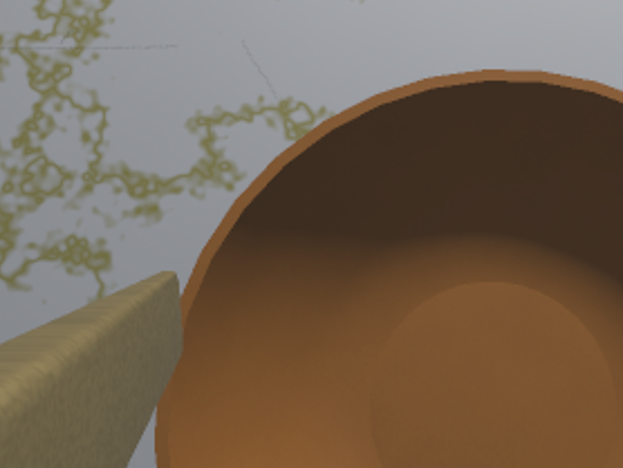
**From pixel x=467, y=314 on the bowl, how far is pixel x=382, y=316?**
~0.024 meters

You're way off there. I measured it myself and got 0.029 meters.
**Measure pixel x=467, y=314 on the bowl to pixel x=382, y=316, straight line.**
0.029 meters

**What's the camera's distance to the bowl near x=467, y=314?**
~0.298 meters

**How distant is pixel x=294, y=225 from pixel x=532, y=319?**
~0.089 meters

